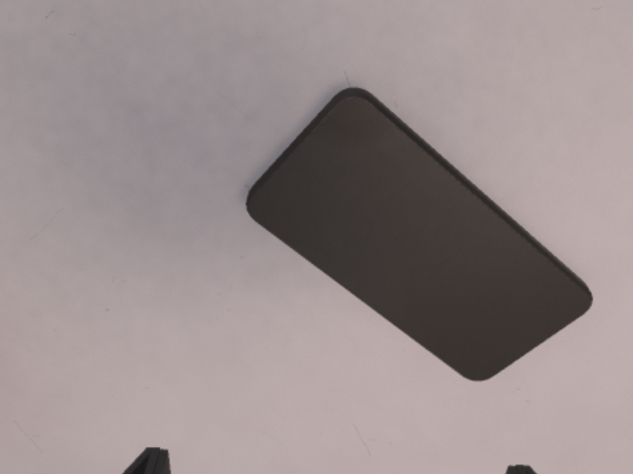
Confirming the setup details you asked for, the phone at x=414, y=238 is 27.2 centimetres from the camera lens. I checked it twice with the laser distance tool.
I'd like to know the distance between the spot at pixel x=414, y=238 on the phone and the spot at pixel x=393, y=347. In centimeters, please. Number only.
7.2

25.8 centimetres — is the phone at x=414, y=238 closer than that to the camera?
Nope.

